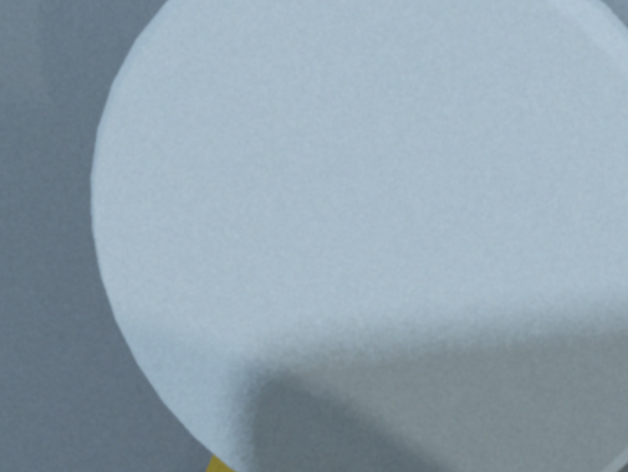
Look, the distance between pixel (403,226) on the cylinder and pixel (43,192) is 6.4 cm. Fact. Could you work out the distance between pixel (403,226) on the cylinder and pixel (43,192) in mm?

64 mm.

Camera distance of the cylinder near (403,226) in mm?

Approximately 54 mm.

